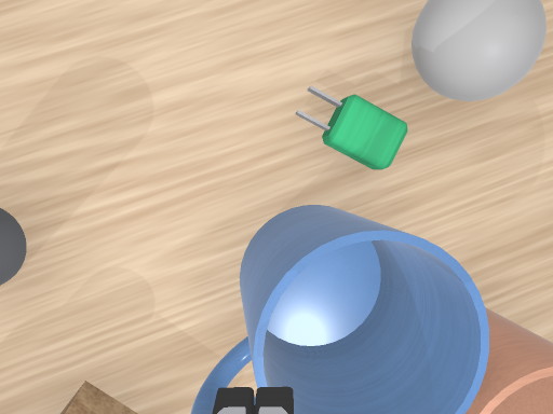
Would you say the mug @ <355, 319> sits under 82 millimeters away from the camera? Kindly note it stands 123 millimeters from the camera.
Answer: nope
